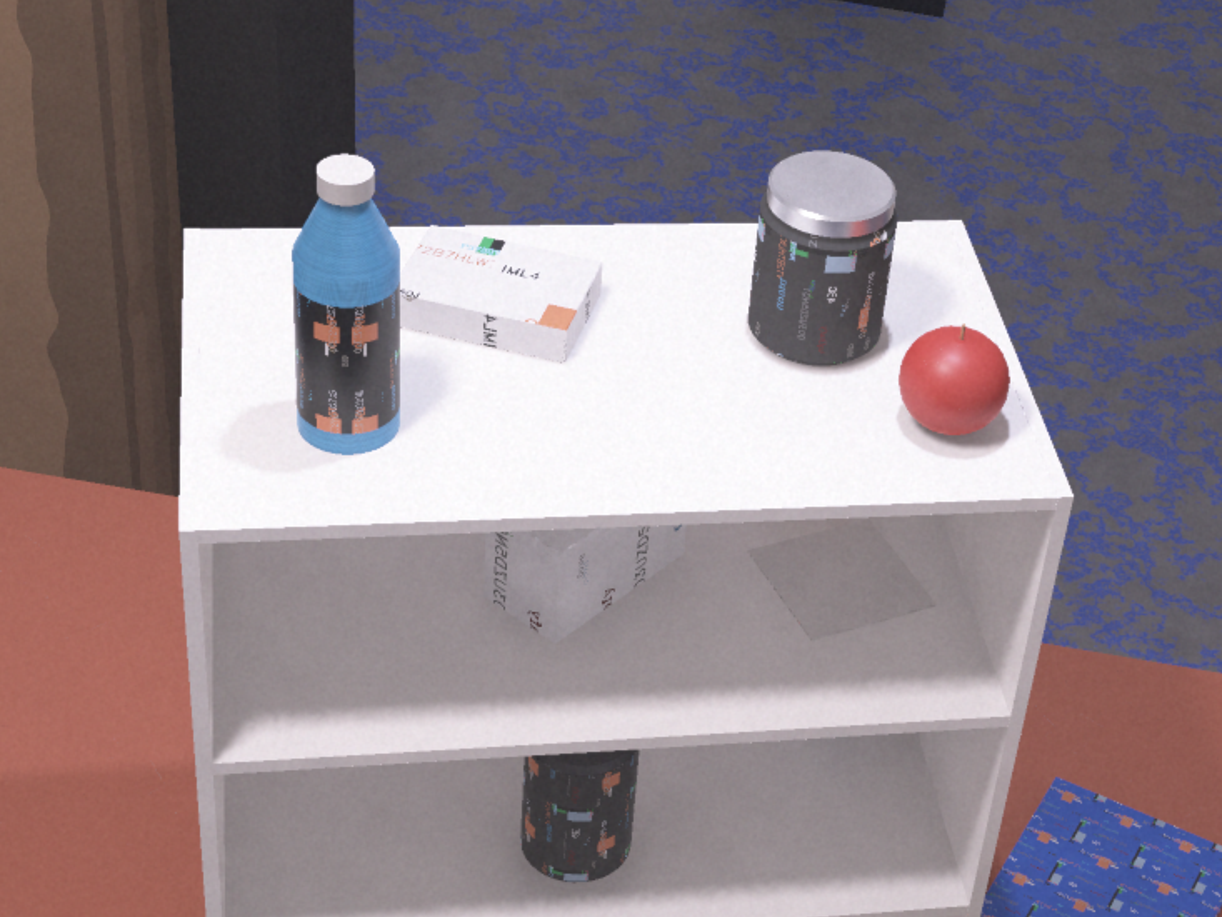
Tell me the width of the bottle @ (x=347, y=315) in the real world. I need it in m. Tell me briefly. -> Measured across, the bottle @ (x=347, y=315) comes to 0.06m.
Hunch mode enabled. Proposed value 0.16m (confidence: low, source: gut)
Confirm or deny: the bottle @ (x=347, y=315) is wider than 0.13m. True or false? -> False
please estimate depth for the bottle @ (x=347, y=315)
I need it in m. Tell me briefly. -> The distance between the lens and the bottle @ (x=347, y=315) is 1.34m.
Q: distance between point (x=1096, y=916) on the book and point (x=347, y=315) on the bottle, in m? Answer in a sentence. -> A string stretched from point (x=1096, y=916) on the book to point (x=347, y=315) on the bottle would measure 0.85m.
